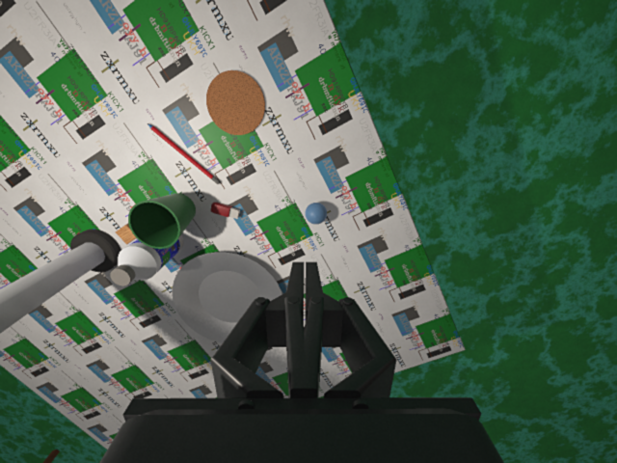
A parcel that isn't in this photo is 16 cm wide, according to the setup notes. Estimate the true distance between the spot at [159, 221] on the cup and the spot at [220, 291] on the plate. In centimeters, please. roughly 19.1 cm
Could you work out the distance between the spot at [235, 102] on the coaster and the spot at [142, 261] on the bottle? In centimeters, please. roughly 29.7 cm
